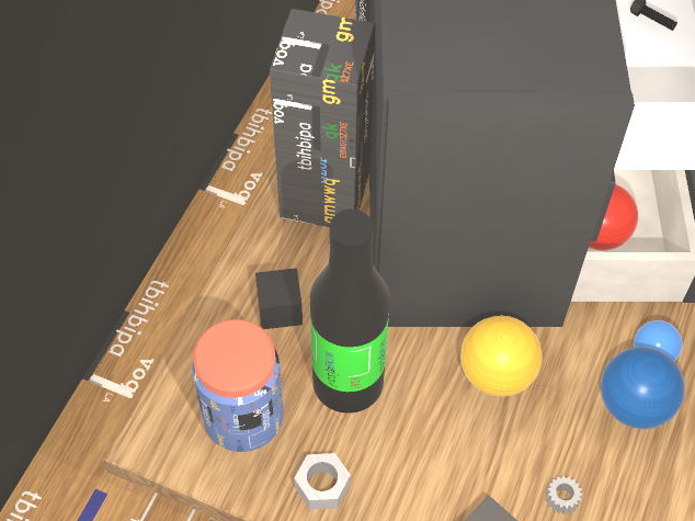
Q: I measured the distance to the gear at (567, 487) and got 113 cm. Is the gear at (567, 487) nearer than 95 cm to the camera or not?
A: No.
